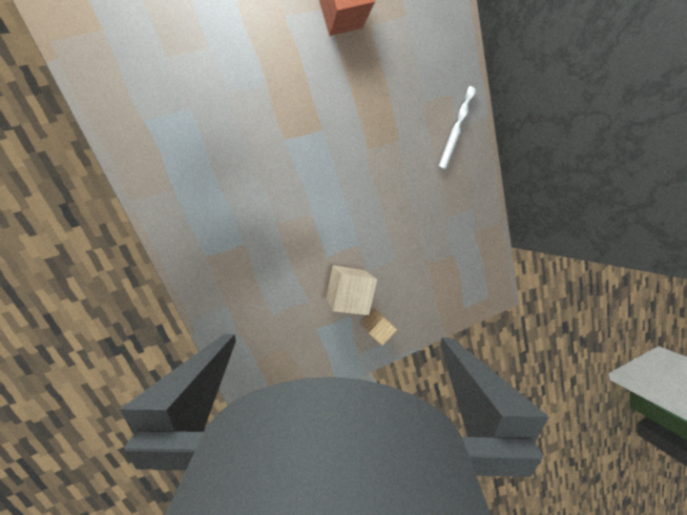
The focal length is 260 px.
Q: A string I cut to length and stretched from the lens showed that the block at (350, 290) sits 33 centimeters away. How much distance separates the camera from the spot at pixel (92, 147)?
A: 28 centimeters
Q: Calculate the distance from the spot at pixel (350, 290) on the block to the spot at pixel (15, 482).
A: 196.7 centimeters
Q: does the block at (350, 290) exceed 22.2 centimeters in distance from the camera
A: Yes
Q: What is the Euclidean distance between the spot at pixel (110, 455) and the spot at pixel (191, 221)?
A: 165.7 centimeters
